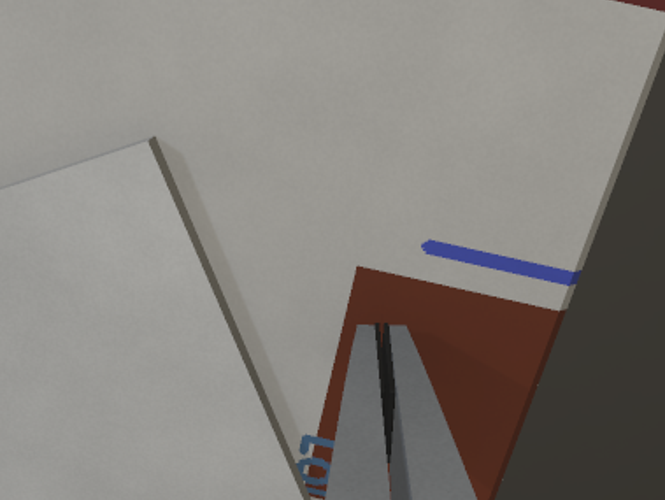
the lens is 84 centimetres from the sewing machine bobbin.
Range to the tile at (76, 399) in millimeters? 163 mm
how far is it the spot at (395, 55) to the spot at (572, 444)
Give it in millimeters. 1171 mm
